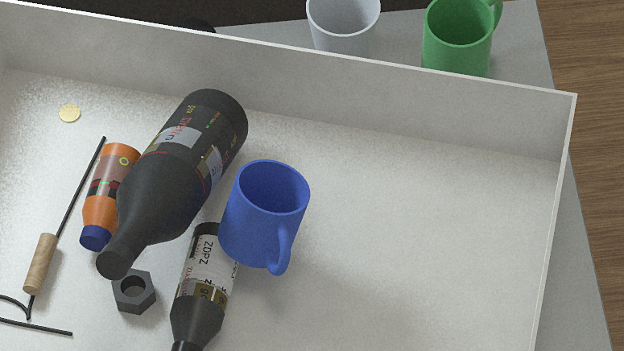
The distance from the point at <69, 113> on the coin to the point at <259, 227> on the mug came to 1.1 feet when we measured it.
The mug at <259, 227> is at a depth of 6.4 feet.
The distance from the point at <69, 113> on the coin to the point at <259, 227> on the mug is 1.1 feet.
